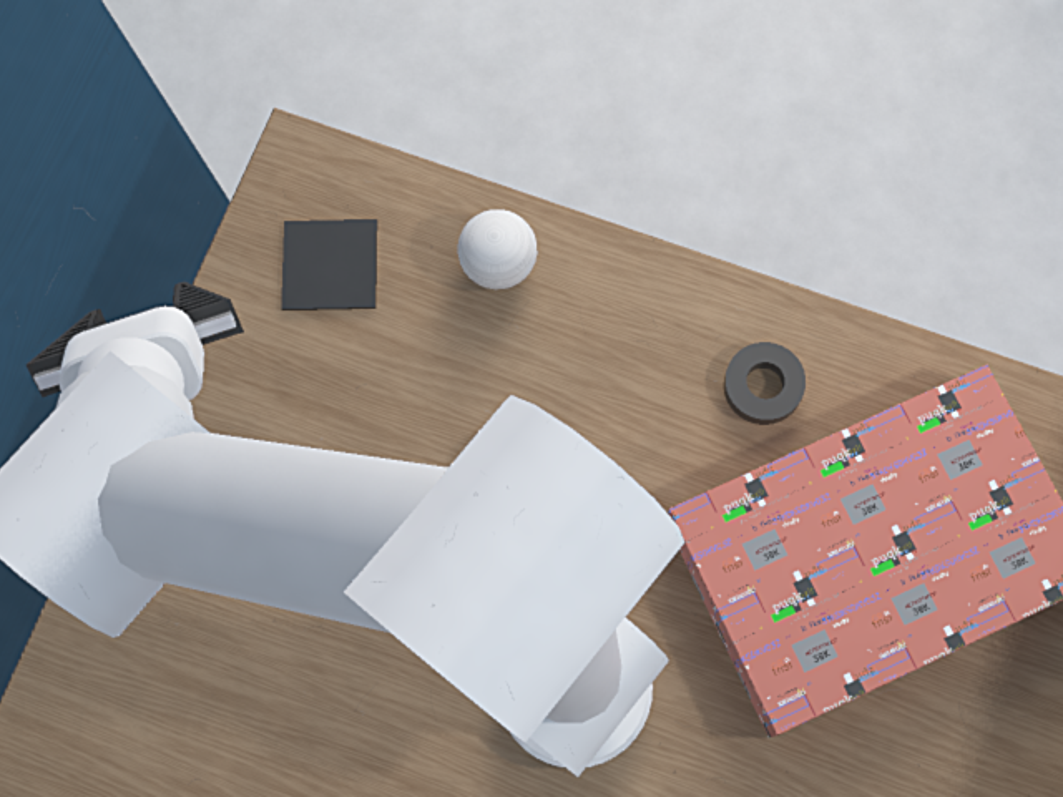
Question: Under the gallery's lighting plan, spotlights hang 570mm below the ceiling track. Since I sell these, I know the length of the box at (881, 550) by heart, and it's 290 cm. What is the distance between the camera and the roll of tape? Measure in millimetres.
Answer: 1214mm

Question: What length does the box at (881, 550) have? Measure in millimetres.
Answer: It looks closer to 287mm, so I'd double-check that 290 cm.

